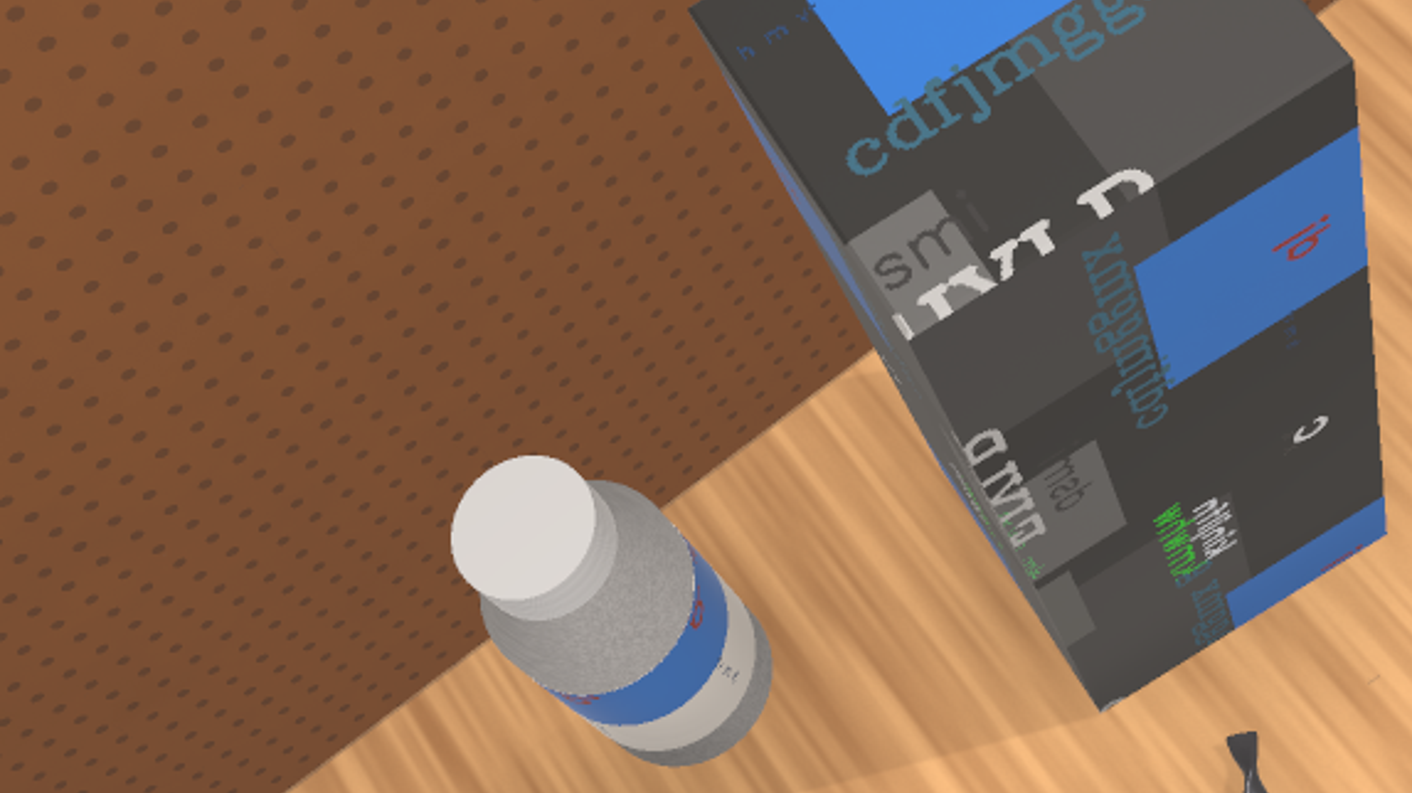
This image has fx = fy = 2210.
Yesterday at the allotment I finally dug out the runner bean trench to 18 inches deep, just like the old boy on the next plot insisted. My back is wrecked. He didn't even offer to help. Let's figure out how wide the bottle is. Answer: 1.6 inches
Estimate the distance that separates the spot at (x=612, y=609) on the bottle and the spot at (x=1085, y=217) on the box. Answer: 6.4 inches
